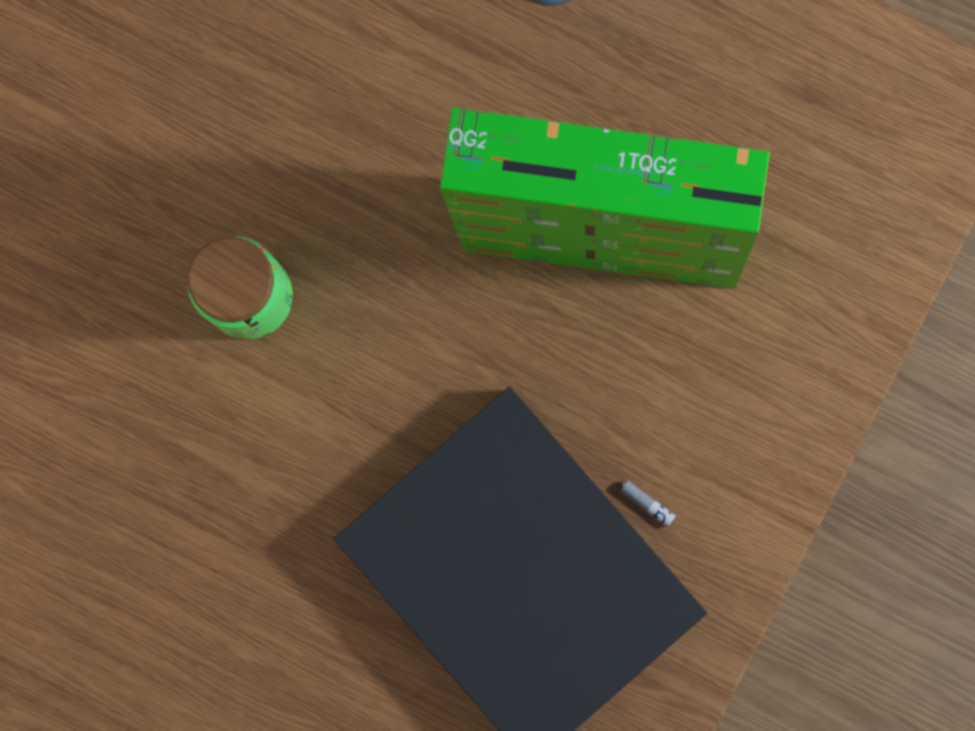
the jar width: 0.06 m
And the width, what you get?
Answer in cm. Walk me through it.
Real size: about 6.0 cm (as stated)
So the width is 6.0 cm.
